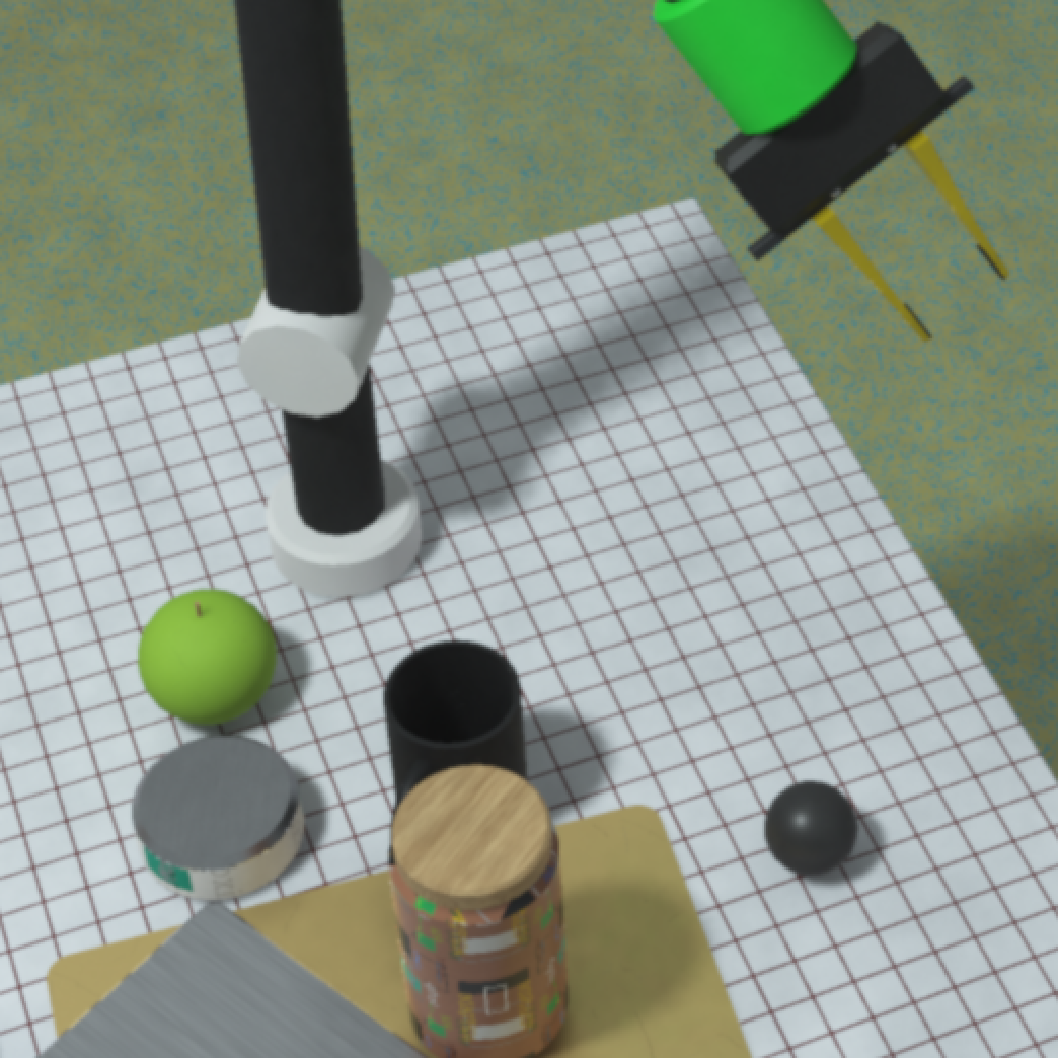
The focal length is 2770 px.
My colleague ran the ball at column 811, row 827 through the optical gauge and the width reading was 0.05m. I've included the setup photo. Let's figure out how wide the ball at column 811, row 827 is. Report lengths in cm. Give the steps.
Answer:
True size: about 5.0 cm, as given
So the width is 5.0 cm.
